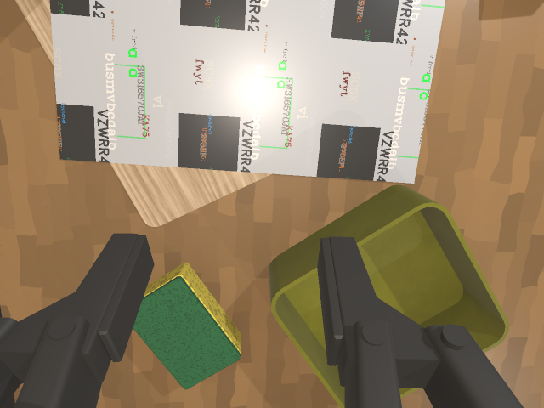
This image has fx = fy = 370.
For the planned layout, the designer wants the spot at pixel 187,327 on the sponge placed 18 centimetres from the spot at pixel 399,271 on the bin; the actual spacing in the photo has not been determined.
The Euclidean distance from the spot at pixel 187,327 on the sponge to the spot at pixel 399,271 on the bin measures 19.3 centimetres.
